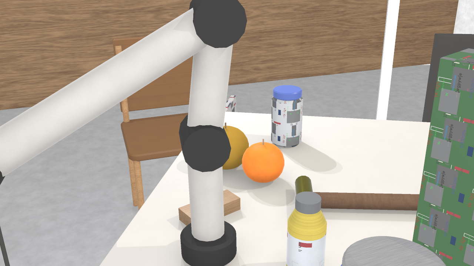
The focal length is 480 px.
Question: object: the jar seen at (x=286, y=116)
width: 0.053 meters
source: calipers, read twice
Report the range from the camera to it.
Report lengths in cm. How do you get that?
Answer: Real span ≈ 5.3 cm (as stated)
Edges: (271, 116), (302, 116)
Span in the image = 302 - 271 = 31 px
Depth = focal length * real span / span in the image = 480 * 5.3 / 31 = 82.1 cm
